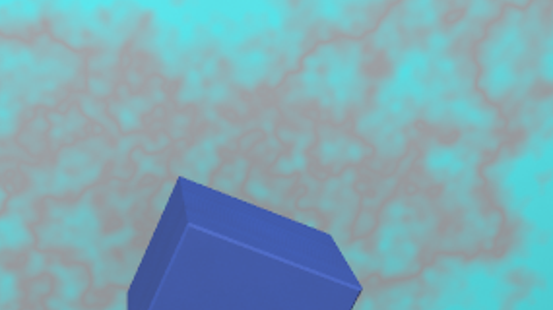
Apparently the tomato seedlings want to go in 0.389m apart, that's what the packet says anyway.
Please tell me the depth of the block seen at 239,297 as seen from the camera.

0.237m

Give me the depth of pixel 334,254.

0.261m

